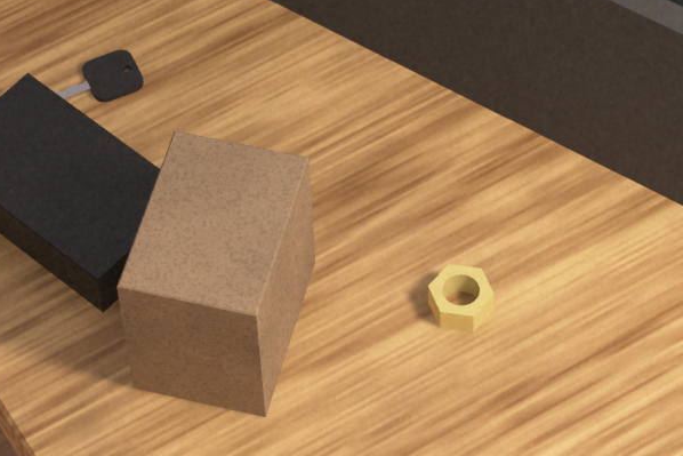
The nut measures 2.8 cm across.
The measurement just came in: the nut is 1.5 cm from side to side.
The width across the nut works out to 1.5 cm.
